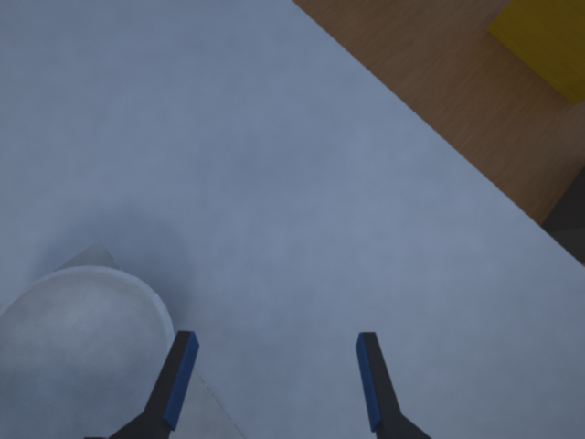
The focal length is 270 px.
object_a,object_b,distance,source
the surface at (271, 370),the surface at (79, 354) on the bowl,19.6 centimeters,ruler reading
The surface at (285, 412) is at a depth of 29.2 centimeters.
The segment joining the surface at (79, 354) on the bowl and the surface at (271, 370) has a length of 19.6 centimeters.
